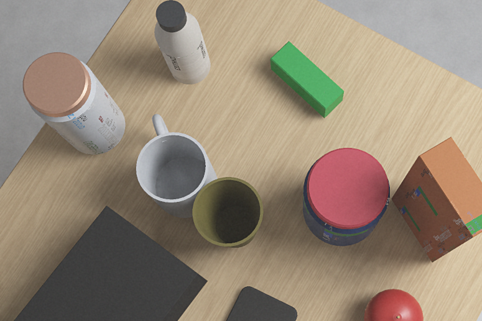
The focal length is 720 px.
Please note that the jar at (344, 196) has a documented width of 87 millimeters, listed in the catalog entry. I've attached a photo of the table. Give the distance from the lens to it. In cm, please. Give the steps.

True span ≈ 8.7 cm (as stated)
Opposite edges: (303, 196), (389, 196)
Span in pixels = 389 − 303 = 86 px
Distance = focal length × true span ÷ span in pixels = 720 × 8.7 ÷ 86 = 72.8 cm
